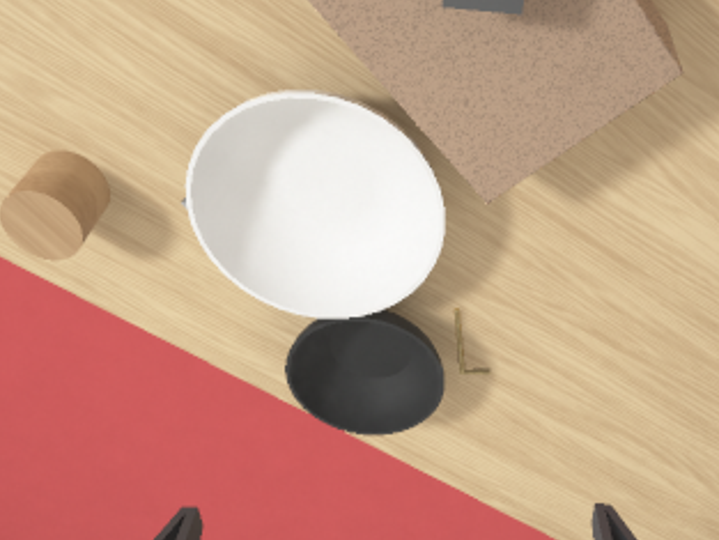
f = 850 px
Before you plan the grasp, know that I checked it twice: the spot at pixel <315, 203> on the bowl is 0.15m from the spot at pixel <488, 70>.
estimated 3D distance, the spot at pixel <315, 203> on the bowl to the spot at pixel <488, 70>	0.15m
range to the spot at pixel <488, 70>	0.385m
